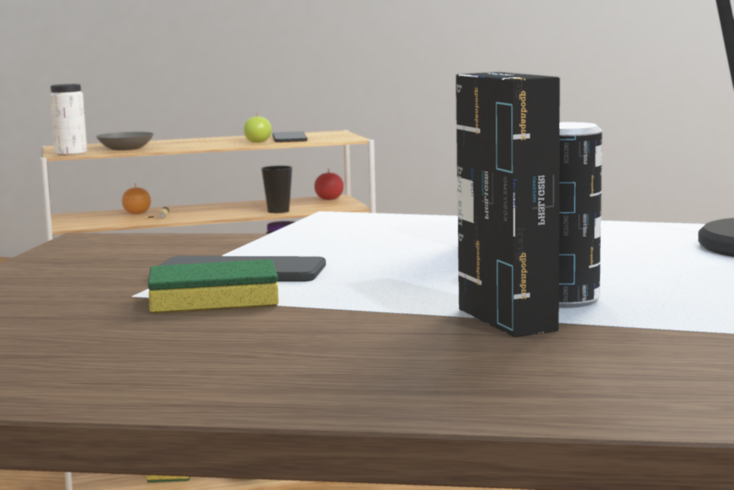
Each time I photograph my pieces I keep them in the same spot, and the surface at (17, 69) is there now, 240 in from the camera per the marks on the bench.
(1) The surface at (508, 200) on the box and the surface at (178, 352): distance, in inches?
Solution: 11.1 in
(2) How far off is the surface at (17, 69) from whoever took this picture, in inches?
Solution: 240 in
